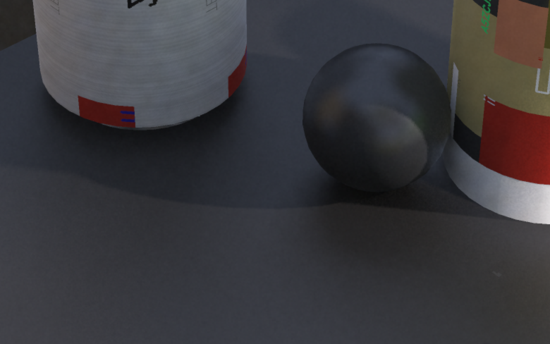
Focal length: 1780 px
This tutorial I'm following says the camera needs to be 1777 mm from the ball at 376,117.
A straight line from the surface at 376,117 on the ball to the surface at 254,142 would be 58 mm long.
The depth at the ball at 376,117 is 490 mm.
